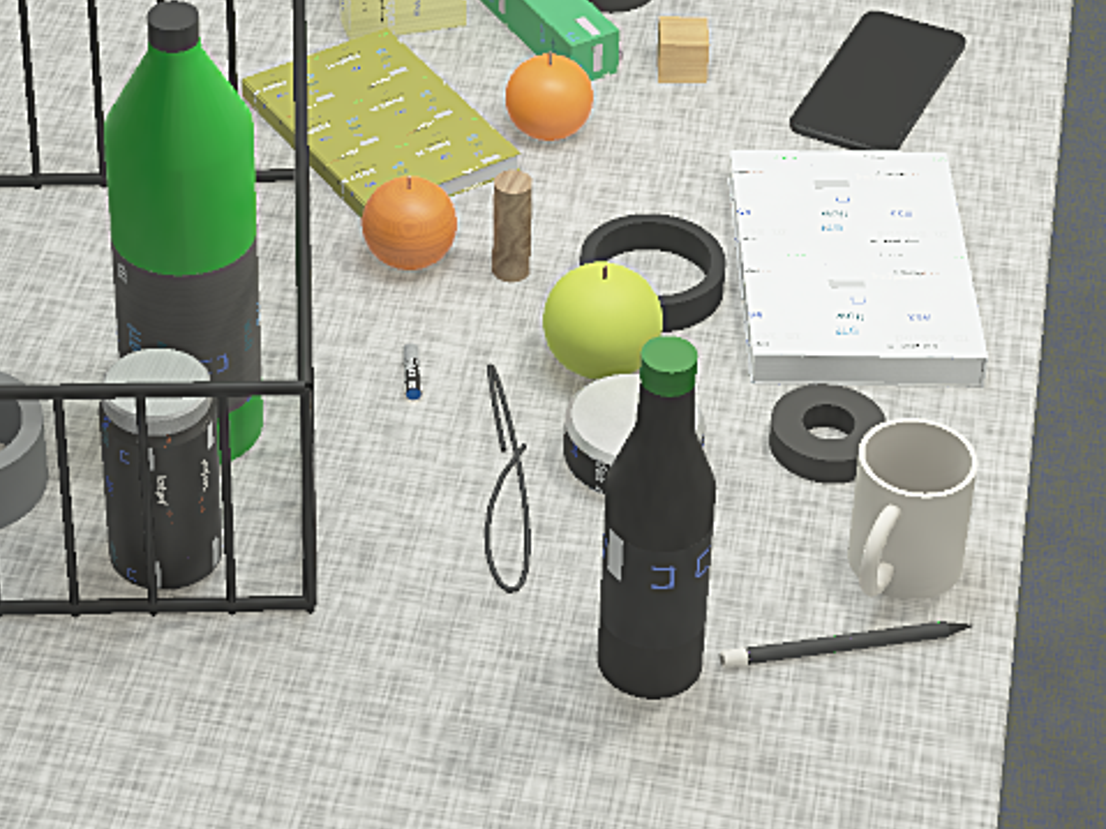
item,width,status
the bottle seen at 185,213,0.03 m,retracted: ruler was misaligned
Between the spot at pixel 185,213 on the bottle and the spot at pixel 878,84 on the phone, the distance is 0.64 m.
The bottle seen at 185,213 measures 0.09 m across.
